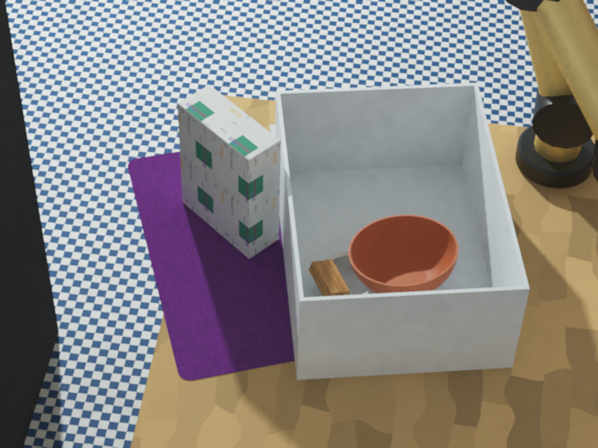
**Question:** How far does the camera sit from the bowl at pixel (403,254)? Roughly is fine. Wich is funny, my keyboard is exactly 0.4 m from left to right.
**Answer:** About 2.1 m

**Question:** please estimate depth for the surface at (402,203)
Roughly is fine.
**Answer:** About 2.2 m

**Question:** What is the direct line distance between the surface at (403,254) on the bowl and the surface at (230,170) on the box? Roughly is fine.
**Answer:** About 0.3 m

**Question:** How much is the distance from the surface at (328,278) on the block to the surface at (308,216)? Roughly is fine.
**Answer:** About 0.2 m

